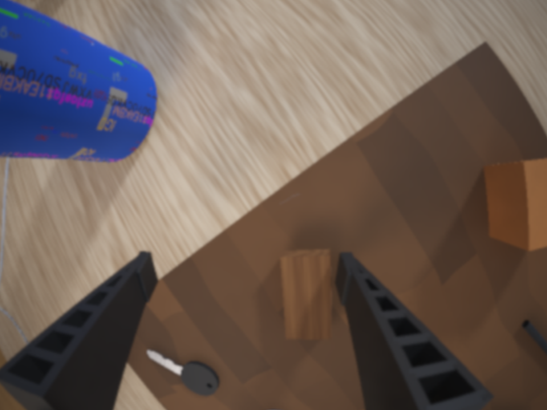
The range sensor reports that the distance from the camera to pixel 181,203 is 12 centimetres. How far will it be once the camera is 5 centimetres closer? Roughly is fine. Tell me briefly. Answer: That comes to 7 centimetres.
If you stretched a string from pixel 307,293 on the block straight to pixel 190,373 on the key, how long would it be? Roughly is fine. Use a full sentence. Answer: A string stretched from pixel 307,293 on the block to pixel 190,373 on the key would measure 8 centimetres.
